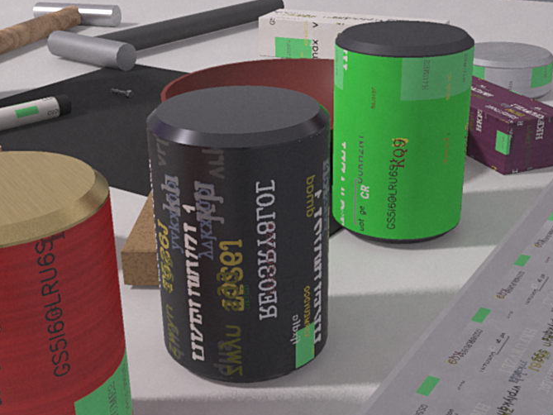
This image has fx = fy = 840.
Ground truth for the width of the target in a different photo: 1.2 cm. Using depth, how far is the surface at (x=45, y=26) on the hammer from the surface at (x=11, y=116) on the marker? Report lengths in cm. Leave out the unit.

34.6

